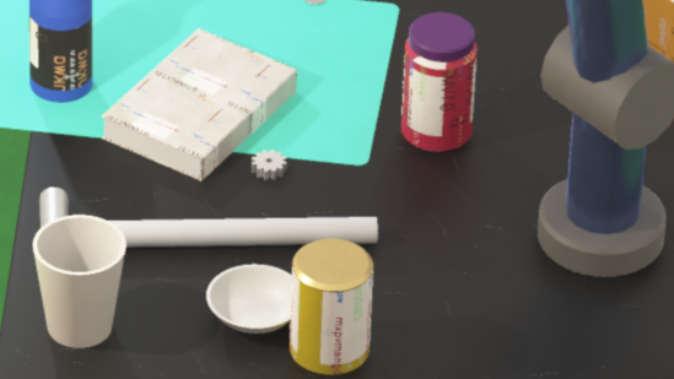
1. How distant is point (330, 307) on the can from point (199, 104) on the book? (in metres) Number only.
0.39
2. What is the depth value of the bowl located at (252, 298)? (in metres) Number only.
4.84
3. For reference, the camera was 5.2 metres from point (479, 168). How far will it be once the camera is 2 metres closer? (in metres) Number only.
3.2
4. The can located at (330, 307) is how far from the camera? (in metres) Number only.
4.89
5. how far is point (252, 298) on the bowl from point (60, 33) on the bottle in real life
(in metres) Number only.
0.38
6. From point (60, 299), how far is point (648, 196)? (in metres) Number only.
0.61
